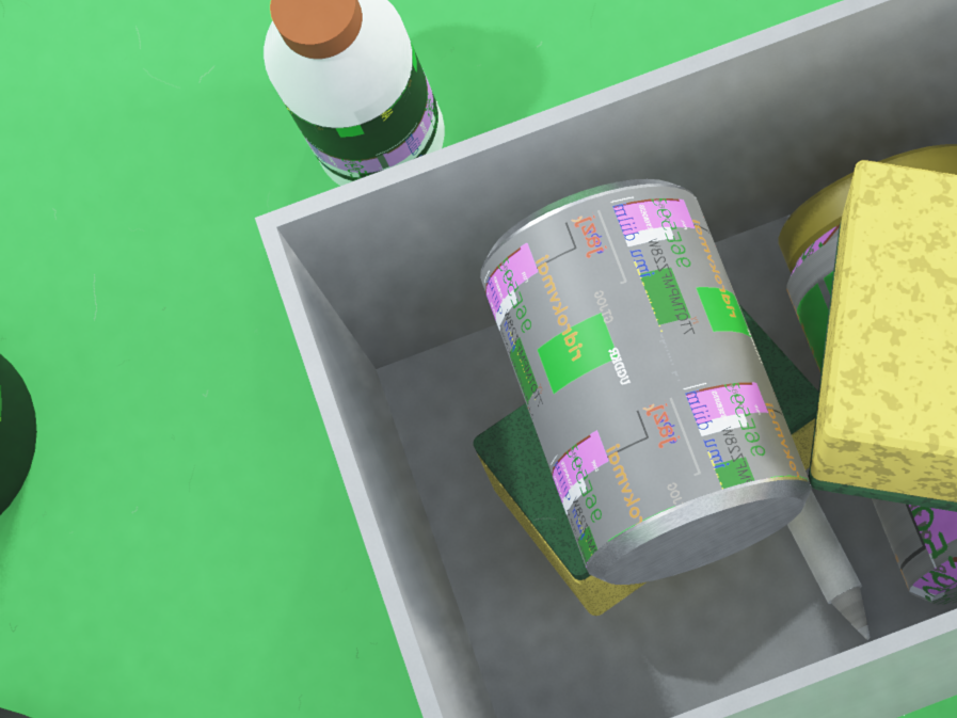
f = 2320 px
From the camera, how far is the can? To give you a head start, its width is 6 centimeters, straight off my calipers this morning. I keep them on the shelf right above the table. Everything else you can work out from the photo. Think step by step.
Physical size ≈ 6.0 cm (given)
Endpoints: (532, 419), (751, 337)
Apparent size = √((751 − 532)² + (419 − 337)²) = 234 px
Distance from the camera = focal length × physical size / apparent size = 2320 × 6.0 / 234 = 59.5 cm
